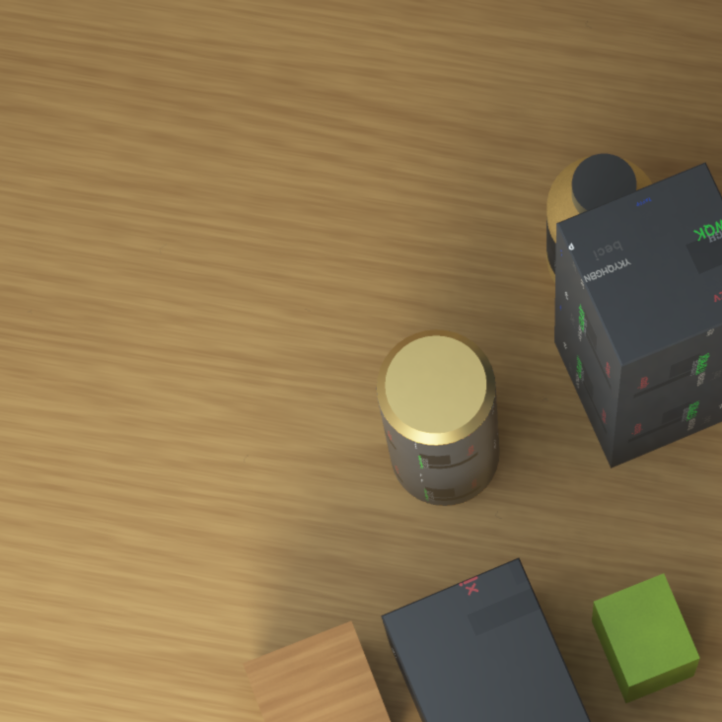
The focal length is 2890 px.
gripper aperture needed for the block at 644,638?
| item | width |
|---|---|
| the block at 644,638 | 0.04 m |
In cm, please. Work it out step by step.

Actual size = 4.0 cm, as given
There's nothing to calculate: the width is 4.0 cm.
